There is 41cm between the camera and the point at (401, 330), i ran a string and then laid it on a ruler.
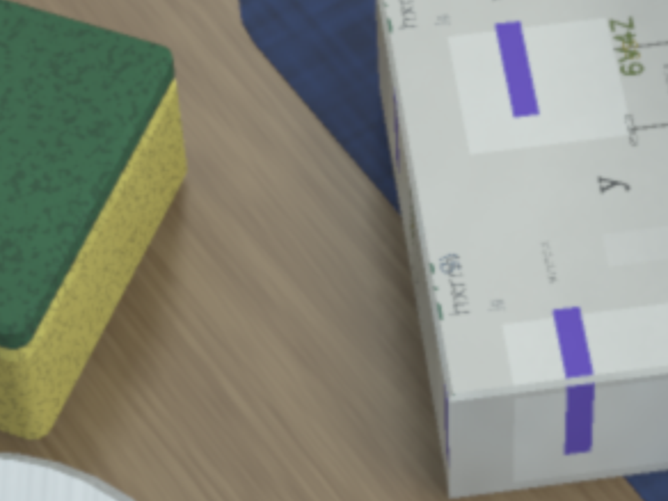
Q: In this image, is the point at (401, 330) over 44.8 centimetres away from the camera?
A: no
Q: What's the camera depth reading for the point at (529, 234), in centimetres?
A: 38.8 centimetres
